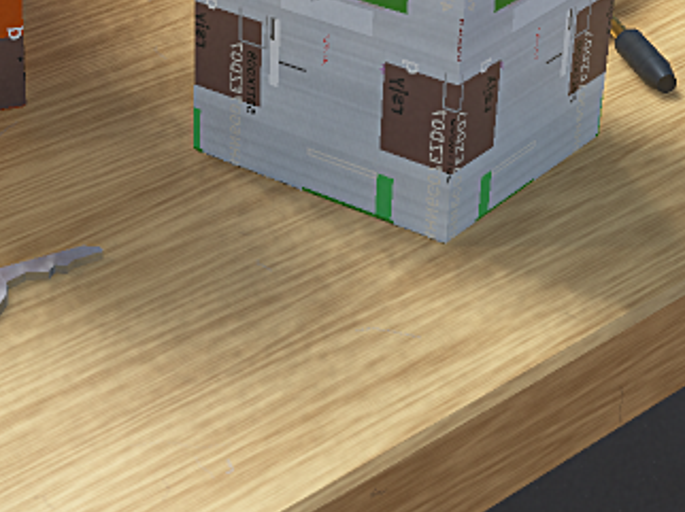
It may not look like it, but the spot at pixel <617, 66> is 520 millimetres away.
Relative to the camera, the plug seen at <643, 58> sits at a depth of 508 millimetres.
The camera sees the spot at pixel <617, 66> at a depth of 520 millimetres.
